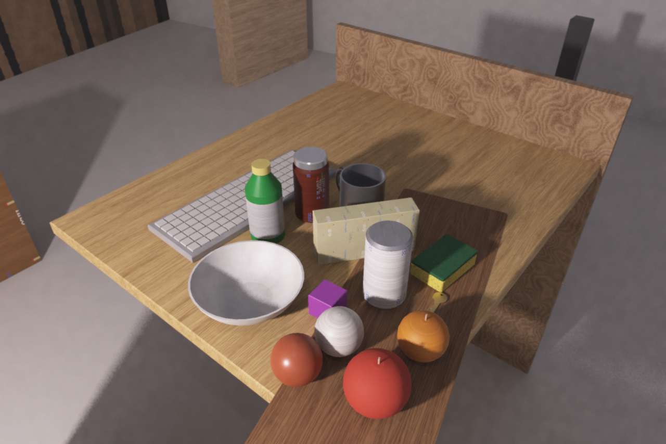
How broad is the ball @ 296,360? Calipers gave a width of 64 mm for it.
64 mm.
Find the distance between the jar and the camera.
876 mm.
